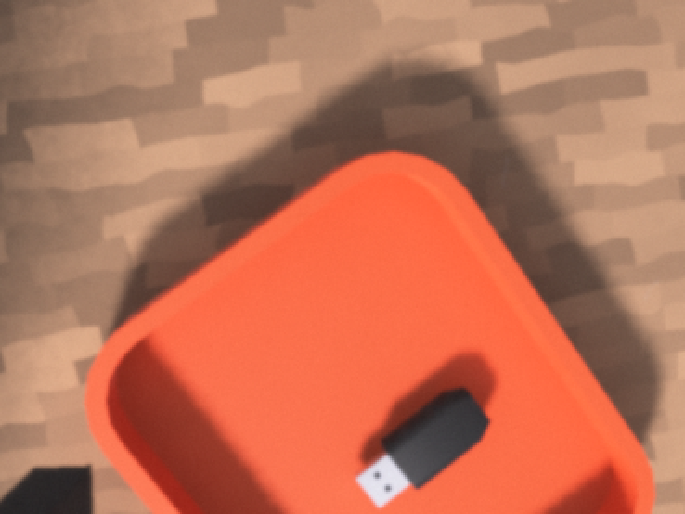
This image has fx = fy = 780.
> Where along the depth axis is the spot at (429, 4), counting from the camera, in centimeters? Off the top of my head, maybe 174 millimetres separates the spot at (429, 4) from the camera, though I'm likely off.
The depth is 22.8 cm.
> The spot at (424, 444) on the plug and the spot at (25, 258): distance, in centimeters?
Estimated: 12.7 cm.
